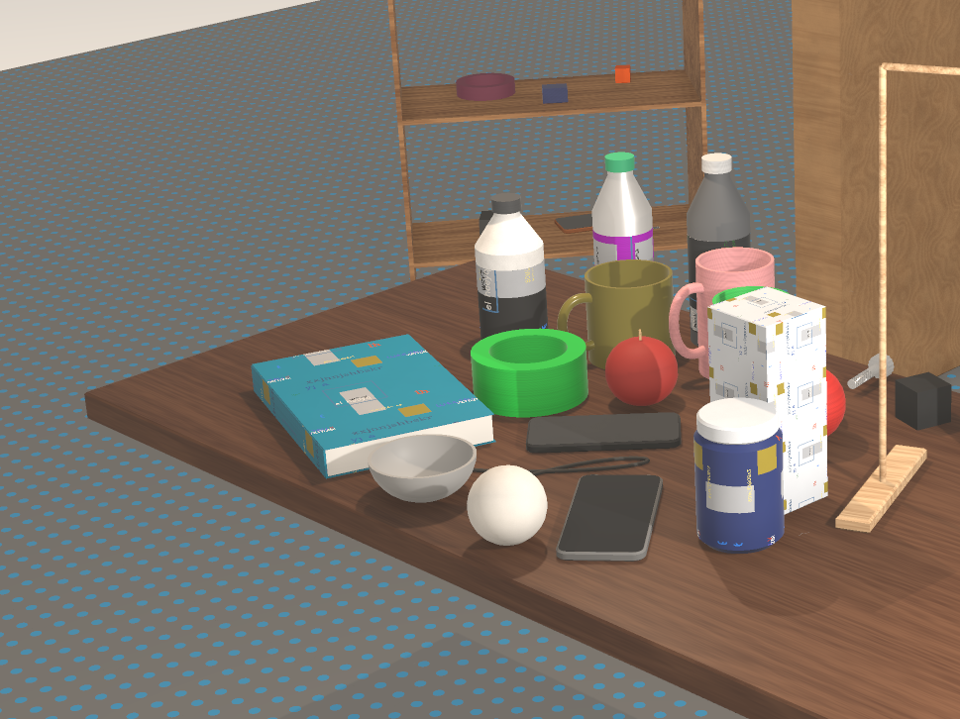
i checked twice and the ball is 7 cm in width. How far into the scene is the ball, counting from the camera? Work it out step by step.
Physical size = 7.0 cm (from the question)
Opposite edges: (471, 487), (542, 523)
Size in the image = sqrt((542 - 471)^2 + (523 - 487)^2) = 80 px
Focal length: about 2200 px
Depth = focal length * physical size / size in the image = 2200 * 7.0 / 80 = 192.5 cm
